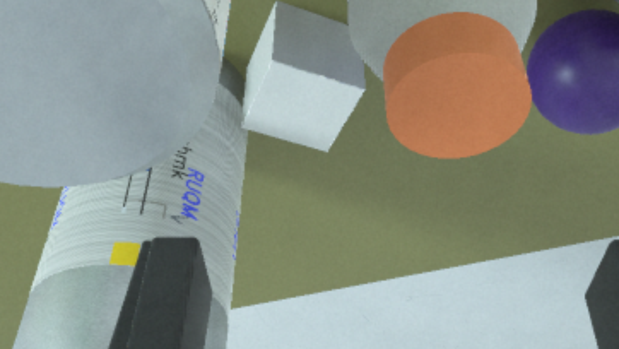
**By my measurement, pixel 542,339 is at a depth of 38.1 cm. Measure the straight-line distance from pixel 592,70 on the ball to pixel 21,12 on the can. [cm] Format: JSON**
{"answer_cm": 15.6}

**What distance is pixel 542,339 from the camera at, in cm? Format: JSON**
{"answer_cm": 38.1}

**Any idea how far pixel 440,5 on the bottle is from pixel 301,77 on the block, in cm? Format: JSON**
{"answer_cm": 7.9}

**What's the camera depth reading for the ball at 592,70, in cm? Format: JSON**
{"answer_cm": 19.4}

